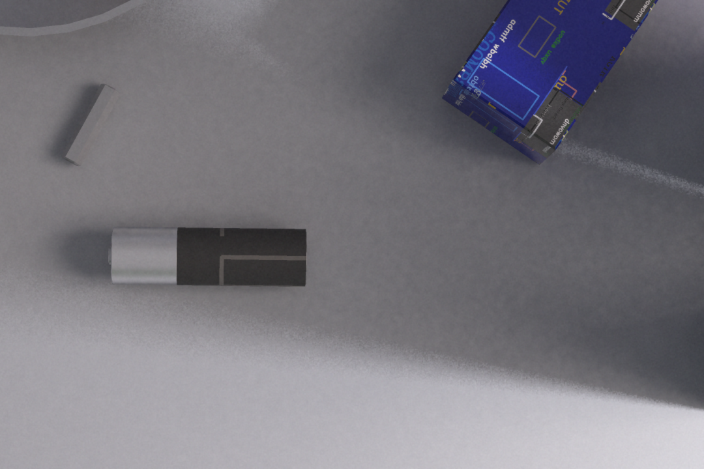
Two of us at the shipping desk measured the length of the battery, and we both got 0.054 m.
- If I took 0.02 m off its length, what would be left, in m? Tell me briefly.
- That comes to 0.034 m.
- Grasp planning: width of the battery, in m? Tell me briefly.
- 0.016 m wide.
